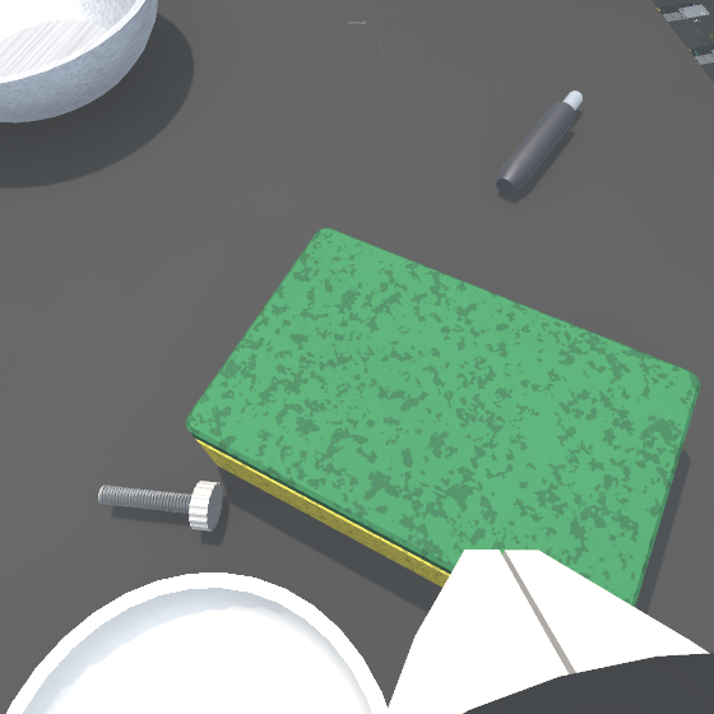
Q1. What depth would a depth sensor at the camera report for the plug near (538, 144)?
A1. 19.7 centimeters

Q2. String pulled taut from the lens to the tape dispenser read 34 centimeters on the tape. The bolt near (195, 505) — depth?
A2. 14.3 centimeters

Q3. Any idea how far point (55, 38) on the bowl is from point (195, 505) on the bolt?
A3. 21.3 centimeters

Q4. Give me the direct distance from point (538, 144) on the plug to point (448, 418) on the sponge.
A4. 11.4 centimeters

